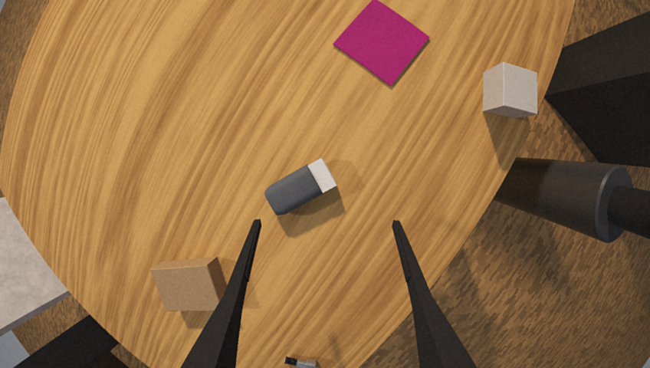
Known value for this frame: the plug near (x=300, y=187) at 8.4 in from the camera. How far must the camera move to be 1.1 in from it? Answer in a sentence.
That comes to 7.3 in.
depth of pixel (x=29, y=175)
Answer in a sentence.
The camera is 10.2 in from pixel (x=29, y=175).
